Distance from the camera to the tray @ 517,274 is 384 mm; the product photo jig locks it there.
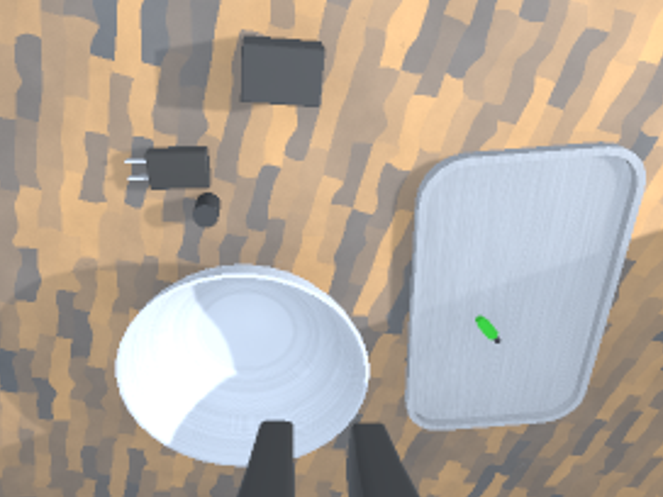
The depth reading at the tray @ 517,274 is 384 mm.
